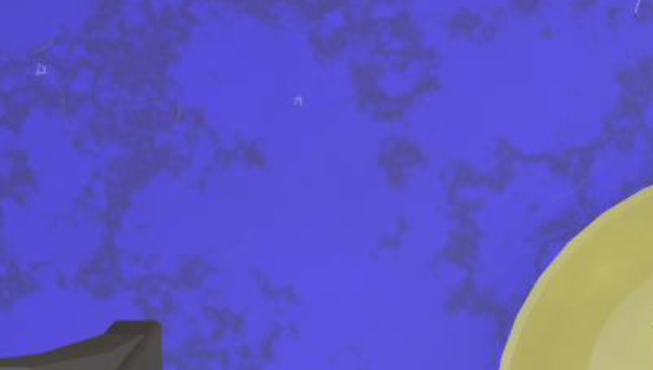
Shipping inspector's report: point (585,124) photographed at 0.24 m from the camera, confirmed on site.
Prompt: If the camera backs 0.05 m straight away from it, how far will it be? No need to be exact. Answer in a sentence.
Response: Going by the figure you gave, it's 0.29 m.

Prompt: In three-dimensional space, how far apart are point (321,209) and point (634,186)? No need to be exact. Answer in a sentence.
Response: I get 0.1 m.

